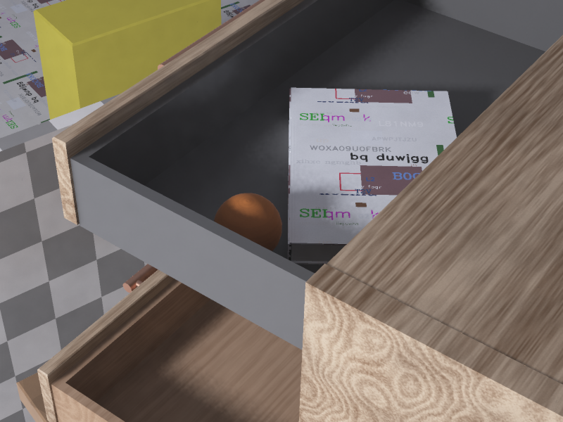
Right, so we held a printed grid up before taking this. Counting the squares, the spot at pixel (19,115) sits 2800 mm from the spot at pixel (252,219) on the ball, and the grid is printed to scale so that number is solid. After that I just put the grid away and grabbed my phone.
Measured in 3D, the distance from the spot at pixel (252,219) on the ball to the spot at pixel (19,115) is 2800 mm.
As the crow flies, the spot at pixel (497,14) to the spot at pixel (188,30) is 1814 mm.
